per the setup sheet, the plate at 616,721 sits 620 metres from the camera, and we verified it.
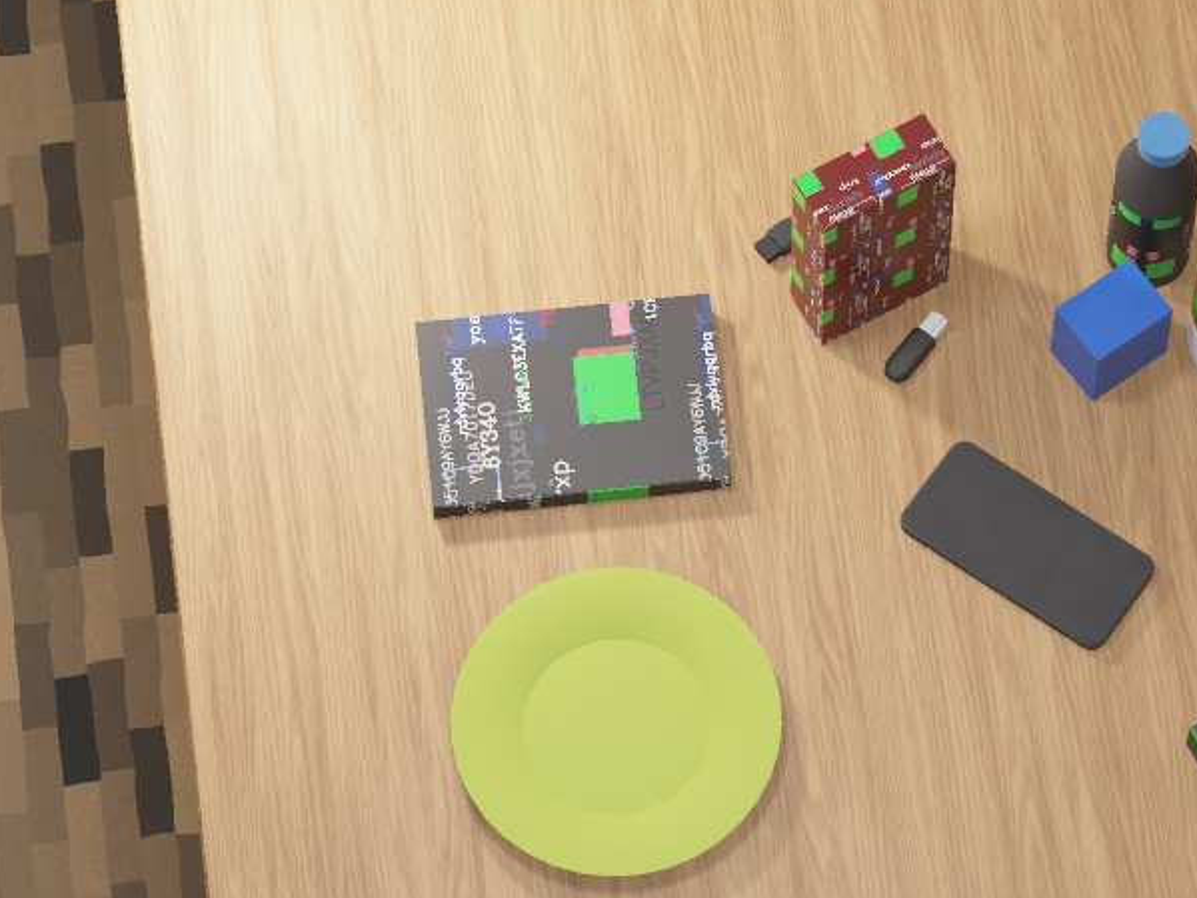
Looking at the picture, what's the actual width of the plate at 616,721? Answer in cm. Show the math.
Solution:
620 metres can't be right, so I'll go by the picture.
Distance from the camera ≈ 345.7 cm
Endpoints: (452, 721), (780, 721)
Size in pixels = 780 - 452 = 328 px
Focal length ≈ 5910 px
Real size = distance from the camera · size in pixels / focal length = 345.7 · 328 / 5910 = 19.2 cm
